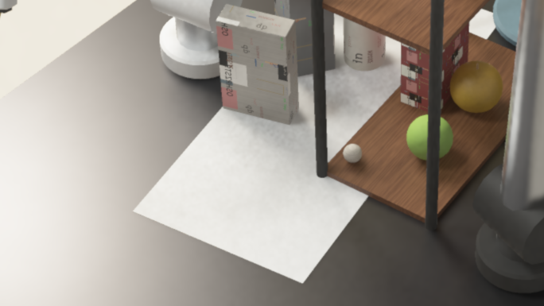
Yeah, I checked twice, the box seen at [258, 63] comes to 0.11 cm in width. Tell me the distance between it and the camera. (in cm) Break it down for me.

0.11 cm can't be right, so I'll go by the picture.
Real size ~ 11.3 cm
Opposite edges: (220, 65), (297, 62)
Size in pixels = sqrt((297 - 220)**2 + (65 - 62)**2) = 77 px
Focal length ~ 1960 px
Distance = focal length * real size / size in pixels = 1960 * 11.3 / 77 = 287.6 cm
